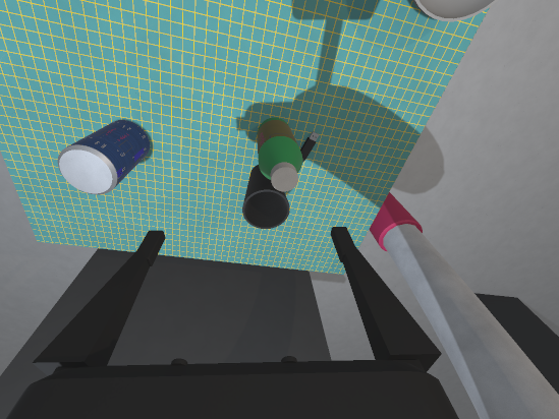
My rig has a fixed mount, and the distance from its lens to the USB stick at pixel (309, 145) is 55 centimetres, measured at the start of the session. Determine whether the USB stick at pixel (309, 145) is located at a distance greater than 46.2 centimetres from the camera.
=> Yes.
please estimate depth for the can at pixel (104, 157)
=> The z-distance from the camera to the can at pixel (104, 157) is 36.8 centimetres.
